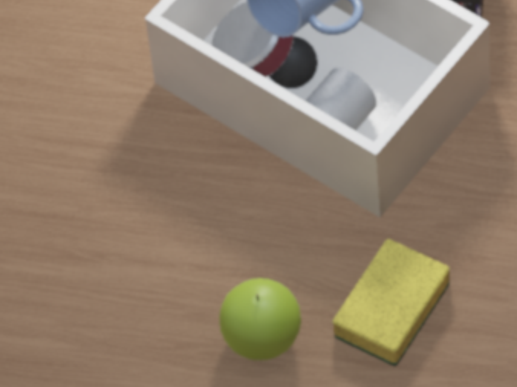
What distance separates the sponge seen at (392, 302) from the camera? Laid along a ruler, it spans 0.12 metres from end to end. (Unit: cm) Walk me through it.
Actual span = 12.0 cm (your figure)
Edges: (360, 350), (421, 256)
Apparent span = √((421 − 360)² + (350 − 256)²) = 112 px
Focal length ≈ 3880 px
Depth = focal length × actual span / apparent span = 3880 × 12.0 / 112 = 415.7 cm
